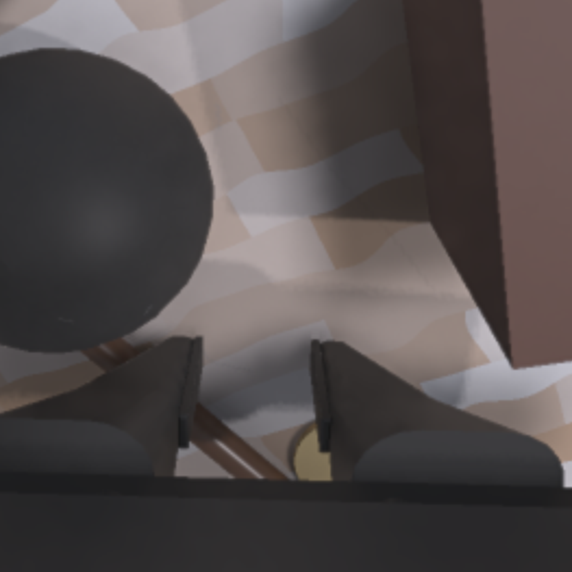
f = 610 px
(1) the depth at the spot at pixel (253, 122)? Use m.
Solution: 0.105
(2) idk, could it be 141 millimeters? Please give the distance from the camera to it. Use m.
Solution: 0.105
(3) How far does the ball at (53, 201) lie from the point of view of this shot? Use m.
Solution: 0.068
